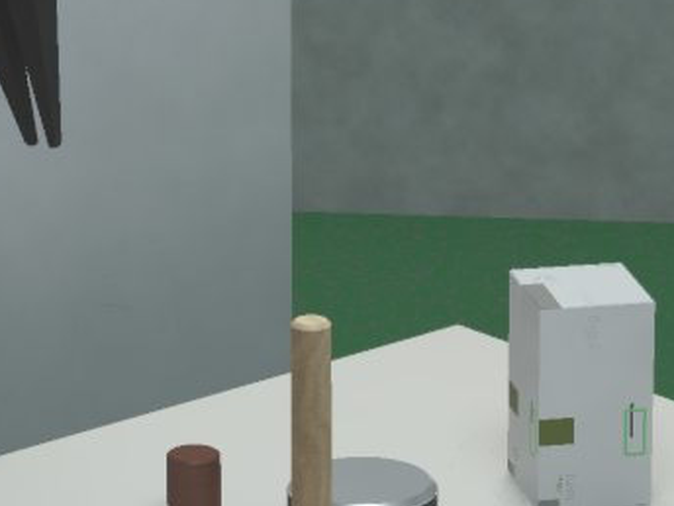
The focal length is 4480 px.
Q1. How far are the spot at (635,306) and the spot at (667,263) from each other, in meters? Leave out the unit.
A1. 2.85

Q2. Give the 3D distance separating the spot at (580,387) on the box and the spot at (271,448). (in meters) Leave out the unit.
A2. 0.22

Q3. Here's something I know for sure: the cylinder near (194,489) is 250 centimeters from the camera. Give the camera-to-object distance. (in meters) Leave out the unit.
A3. 2.5

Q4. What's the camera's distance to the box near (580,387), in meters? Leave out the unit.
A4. 2.52

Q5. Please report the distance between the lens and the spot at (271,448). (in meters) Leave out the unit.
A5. 2.64

